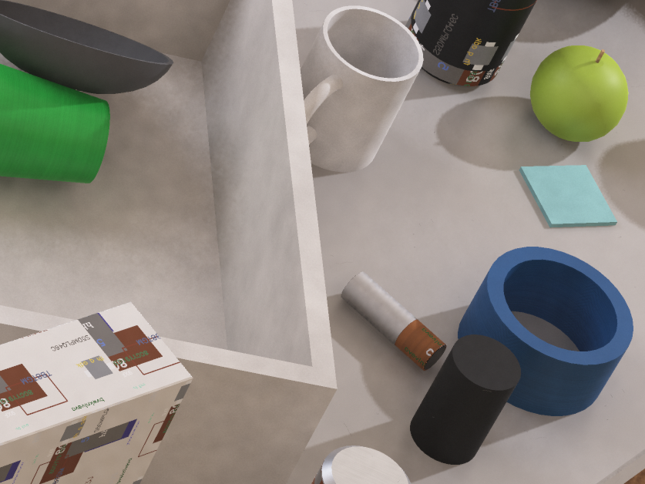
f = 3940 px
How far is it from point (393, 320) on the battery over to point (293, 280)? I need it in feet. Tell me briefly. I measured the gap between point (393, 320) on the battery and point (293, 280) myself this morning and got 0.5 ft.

Straight line: 0.5 ft.

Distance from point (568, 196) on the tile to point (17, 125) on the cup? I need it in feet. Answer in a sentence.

I get 1.3 ft.

